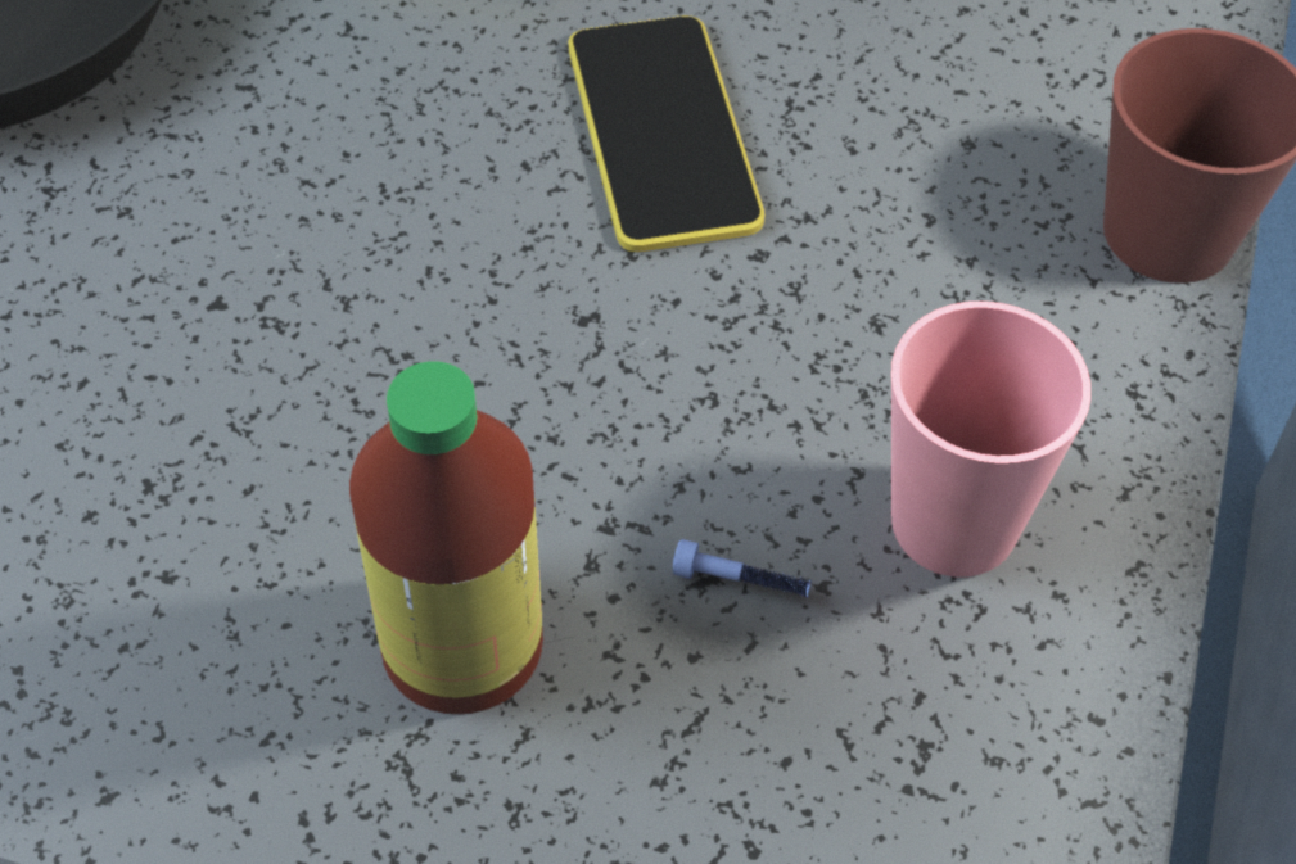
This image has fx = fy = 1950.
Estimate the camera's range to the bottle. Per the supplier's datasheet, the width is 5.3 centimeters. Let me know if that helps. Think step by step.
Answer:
True span ≈ 5.3 cm (given)
Opposite edges: (360, 544), (536, 531)
Apparent span = √((536 - 360)² + (544 - 531)²) = 176 px
Depth = focal length · true span / apparent span = 1950 · 5.3 / 176 = 58.7 cm
